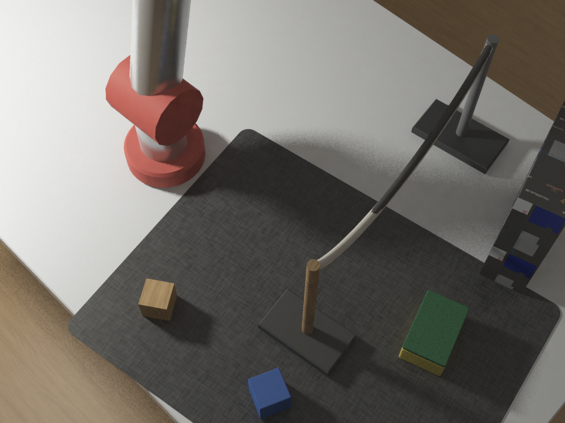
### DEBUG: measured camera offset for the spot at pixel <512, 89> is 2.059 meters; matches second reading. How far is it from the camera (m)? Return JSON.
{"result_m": 2.059}

